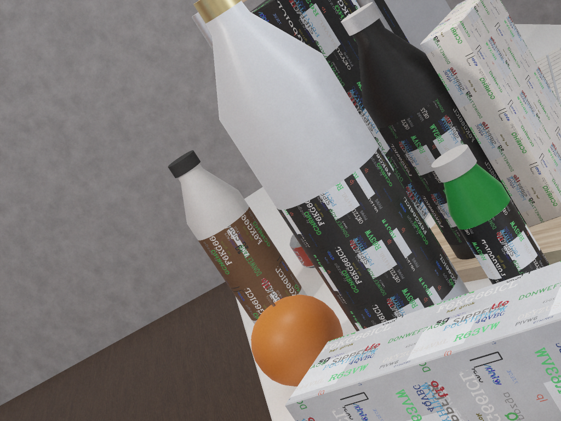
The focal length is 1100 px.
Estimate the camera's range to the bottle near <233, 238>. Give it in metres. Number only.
1.065
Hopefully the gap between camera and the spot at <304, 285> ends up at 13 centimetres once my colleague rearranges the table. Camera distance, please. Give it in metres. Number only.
1.16
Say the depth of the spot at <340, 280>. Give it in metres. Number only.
0.791
